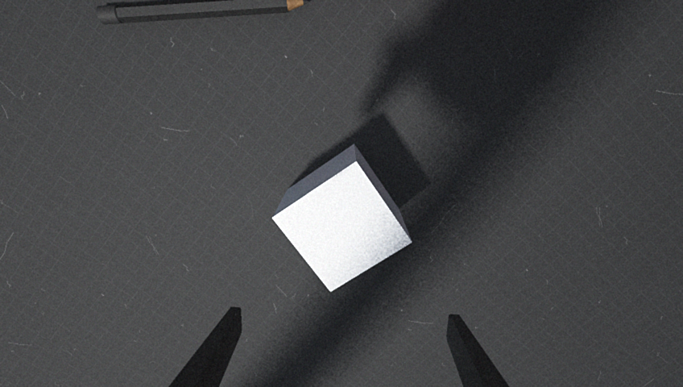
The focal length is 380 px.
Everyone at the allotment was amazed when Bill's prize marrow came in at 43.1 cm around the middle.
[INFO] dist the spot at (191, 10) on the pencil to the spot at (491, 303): 30.5 cm
